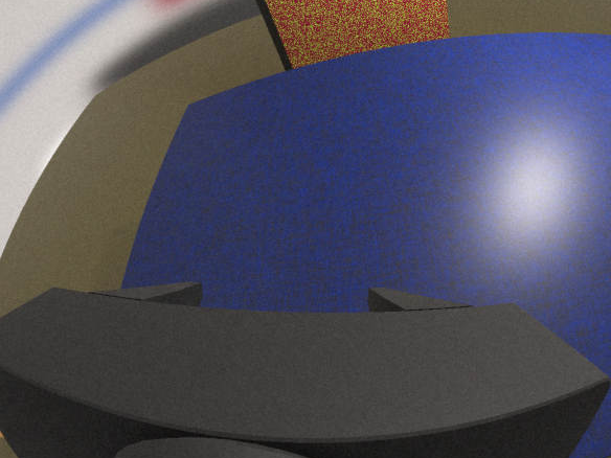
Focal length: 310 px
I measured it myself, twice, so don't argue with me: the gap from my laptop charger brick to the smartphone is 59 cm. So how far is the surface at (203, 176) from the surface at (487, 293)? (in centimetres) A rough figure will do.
64

